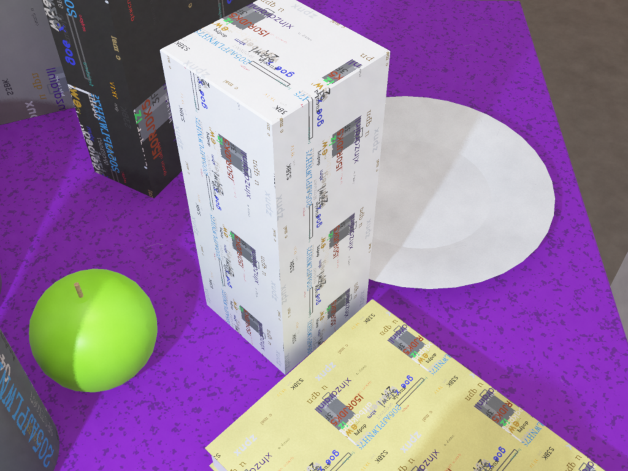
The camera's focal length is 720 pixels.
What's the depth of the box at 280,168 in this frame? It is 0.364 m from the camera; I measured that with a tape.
0.364 m

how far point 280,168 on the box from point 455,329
0.234 m

